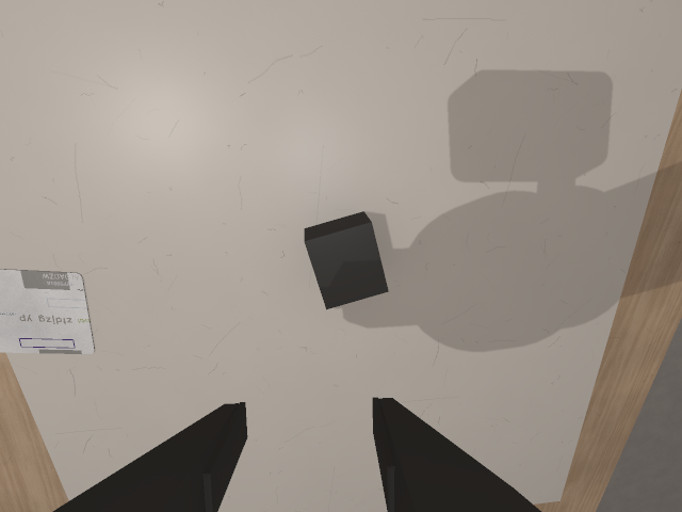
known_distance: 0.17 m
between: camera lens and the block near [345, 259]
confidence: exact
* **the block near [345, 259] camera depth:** 0.17 m
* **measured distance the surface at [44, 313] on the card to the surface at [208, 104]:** 0.15 m
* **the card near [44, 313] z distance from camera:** 0.19 m
